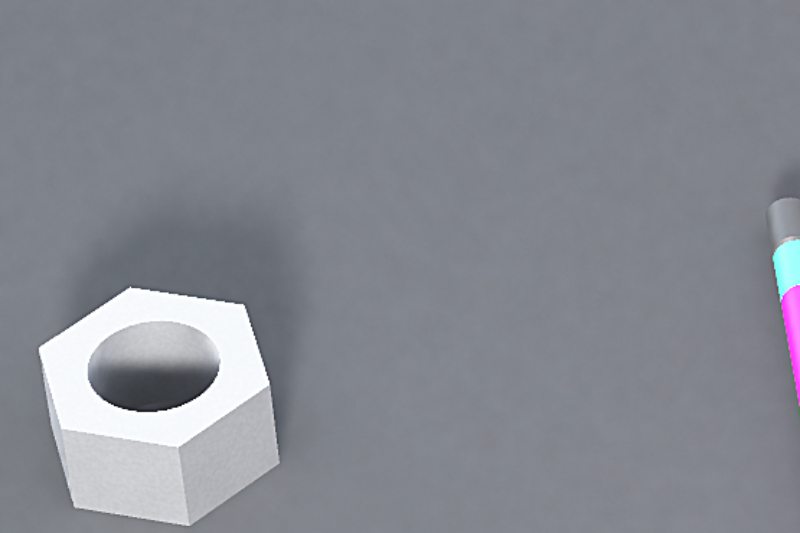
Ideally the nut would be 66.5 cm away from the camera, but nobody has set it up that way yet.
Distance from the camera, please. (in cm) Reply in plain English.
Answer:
About 82.5 cm from the camera.
